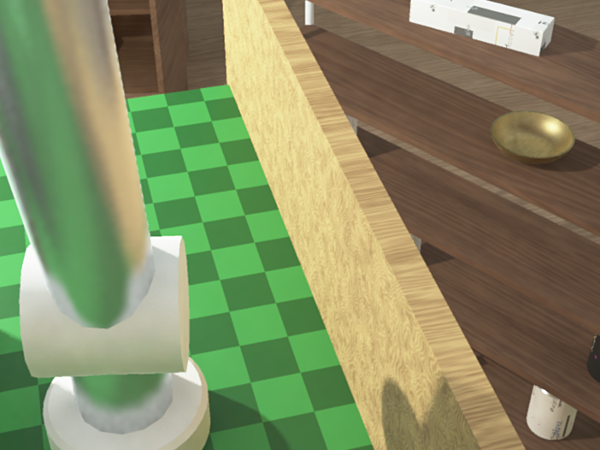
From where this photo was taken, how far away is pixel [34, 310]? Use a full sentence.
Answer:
The camera sees pixel [34, 310] at a depth of 56.9 cm.
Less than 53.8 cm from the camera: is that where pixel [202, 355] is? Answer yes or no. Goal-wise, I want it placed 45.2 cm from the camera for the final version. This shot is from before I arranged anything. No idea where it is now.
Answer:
no
